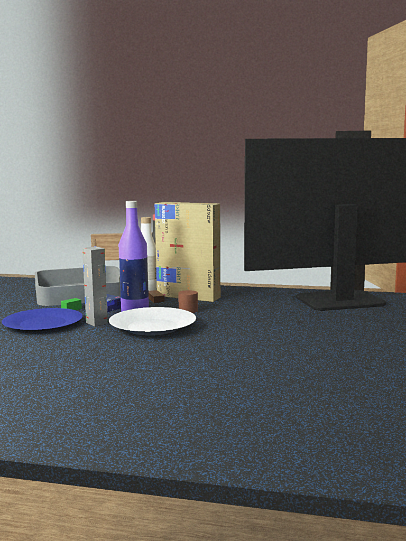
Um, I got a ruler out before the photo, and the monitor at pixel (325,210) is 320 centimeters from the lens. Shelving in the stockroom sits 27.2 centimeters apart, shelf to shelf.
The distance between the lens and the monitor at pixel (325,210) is 320 centimeters.
